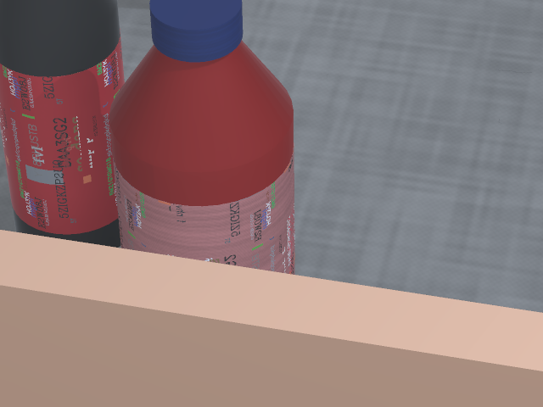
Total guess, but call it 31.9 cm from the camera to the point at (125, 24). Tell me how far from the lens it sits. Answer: approximately 84 cm
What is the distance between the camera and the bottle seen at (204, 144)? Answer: approximately 60 cm
